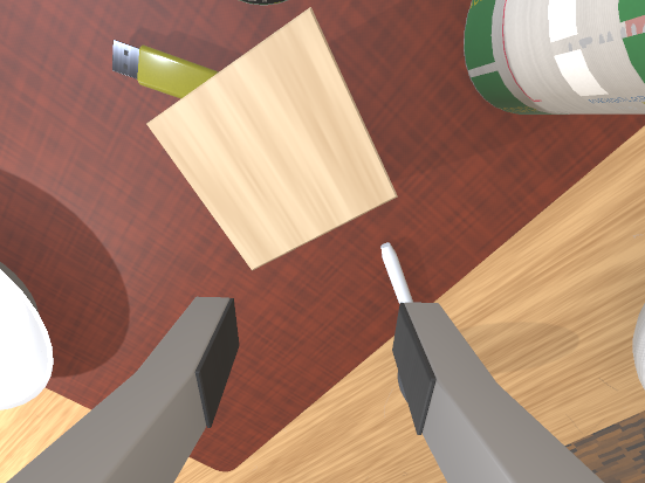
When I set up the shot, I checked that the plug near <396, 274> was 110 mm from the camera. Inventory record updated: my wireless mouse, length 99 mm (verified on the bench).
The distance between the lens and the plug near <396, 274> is 110 mm.
